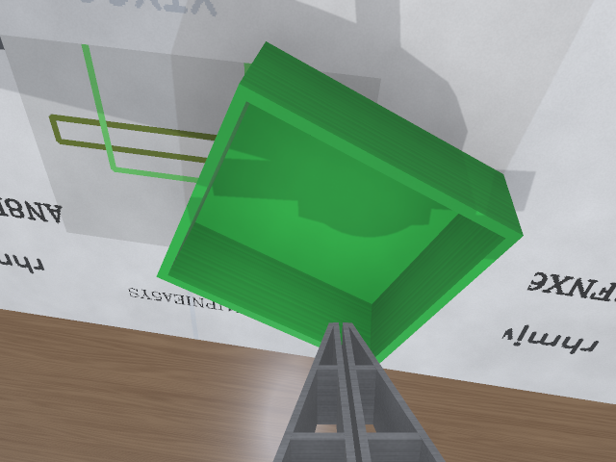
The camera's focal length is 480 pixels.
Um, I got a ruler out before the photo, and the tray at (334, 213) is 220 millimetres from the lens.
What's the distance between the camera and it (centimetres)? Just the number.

22

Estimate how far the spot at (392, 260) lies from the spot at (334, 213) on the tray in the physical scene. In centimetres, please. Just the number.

3.9

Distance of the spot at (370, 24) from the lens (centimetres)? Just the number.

16.9

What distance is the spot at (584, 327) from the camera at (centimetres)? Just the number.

24.8

